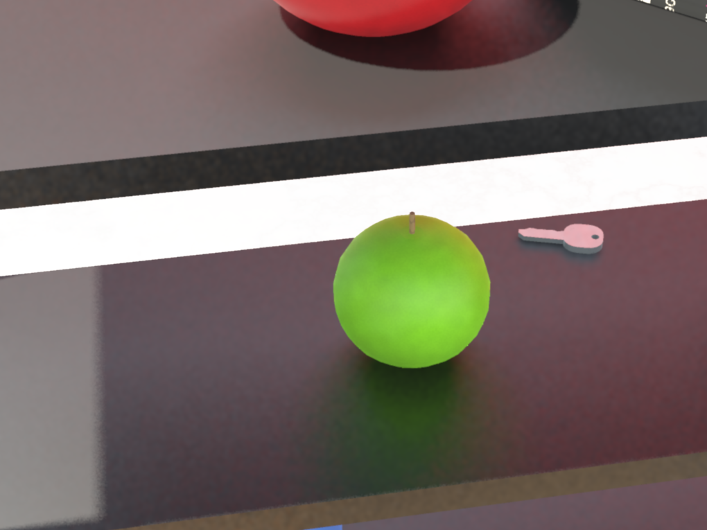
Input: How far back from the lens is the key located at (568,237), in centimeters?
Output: 66.9 centimeters
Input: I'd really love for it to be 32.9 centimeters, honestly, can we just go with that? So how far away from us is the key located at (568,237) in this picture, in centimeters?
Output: 66.9 centimeters
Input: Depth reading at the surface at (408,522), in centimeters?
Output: 75.1 centimeters
